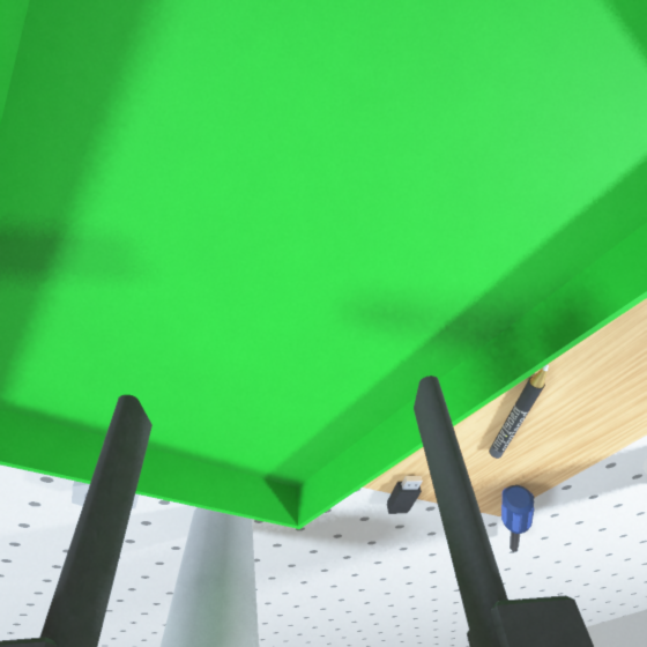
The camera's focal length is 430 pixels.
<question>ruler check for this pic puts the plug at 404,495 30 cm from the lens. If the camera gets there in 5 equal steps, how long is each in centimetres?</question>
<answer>6 centimeters</answer>
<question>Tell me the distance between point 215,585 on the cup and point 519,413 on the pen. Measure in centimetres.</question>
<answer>20.9 centimeters</answer>
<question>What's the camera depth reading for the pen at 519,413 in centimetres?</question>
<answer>24.3 centimeters</answer>
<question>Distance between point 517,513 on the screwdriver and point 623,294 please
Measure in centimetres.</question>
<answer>20.4 centimeters</answer>
